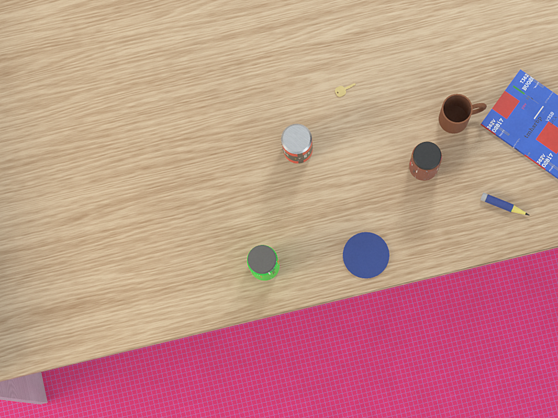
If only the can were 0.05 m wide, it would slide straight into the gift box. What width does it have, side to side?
0.06 m

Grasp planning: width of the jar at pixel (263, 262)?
0.06 m

